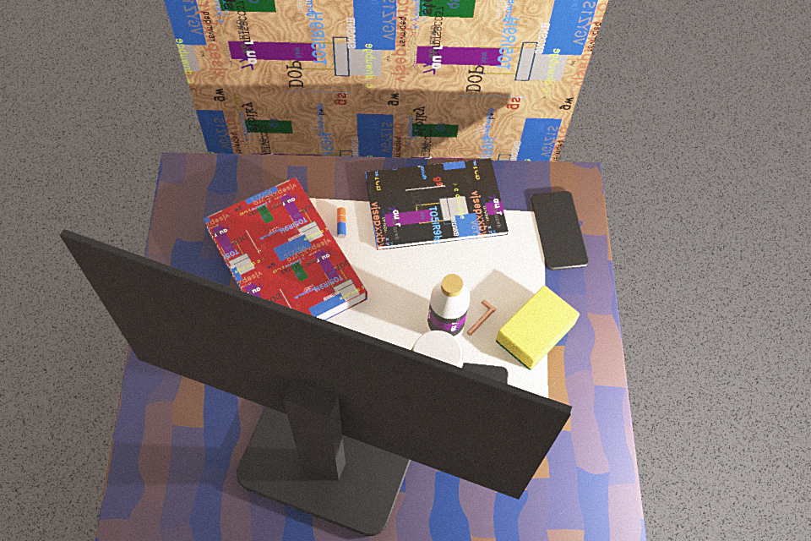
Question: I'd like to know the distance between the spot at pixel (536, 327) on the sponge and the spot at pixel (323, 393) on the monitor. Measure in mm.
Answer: Approximately 423 millimetres.

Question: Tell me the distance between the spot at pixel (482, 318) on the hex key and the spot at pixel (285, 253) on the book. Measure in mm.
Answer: Estimated: 317 millimetres.

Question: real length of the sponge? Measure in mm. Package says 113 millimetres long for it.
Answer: No need to estimate: it's 113 millimetres.

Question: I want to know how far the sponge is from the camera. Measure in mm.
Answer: 1261 millimetres.

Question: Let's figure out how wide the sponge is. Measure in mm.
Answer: 74 millimetres

